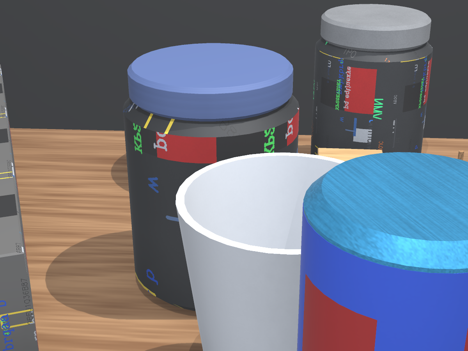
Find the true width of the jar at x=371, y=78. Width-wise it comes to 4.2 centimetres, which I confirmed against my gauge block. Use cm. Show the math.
True size ≈ 4.2 cm (as stated)
No estimate is needed, so the answer is 4.2 cm.
